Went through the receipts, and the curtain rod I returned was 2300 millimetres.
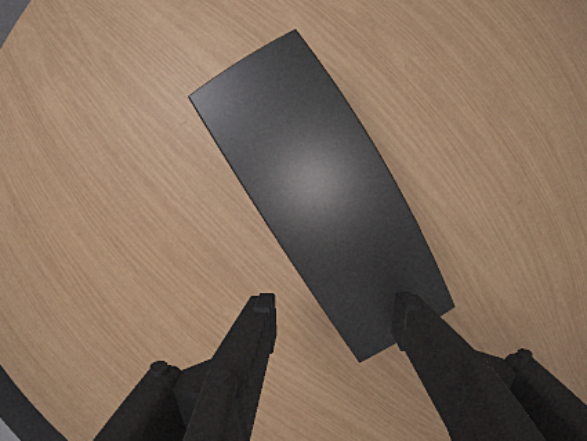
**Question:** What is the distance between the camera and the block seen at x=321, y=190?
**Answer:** About 102 millimetres

